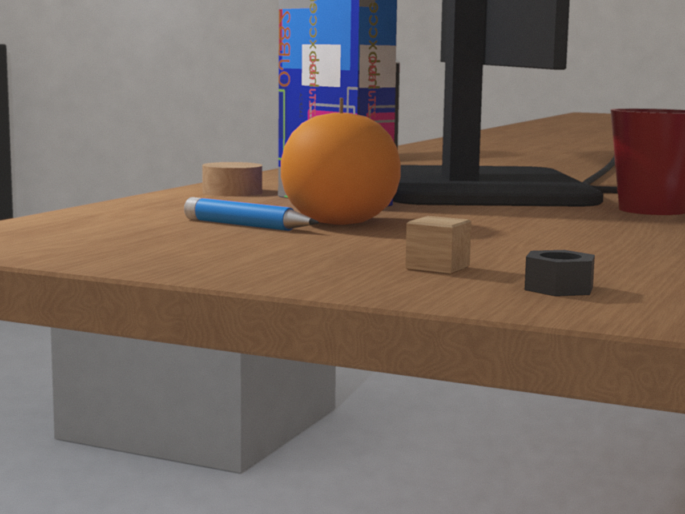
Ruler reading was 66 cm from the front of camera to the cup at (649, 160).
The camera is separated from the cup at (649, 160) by 66 cm.
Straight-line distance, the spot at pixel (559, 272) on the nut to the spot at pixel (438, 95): 249.6 cm.
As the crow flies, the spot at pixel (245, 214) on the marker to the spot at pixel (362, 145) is 7.3 cm.
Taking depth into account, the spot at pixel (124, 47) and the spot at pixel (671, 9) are 141.9 cm apart.
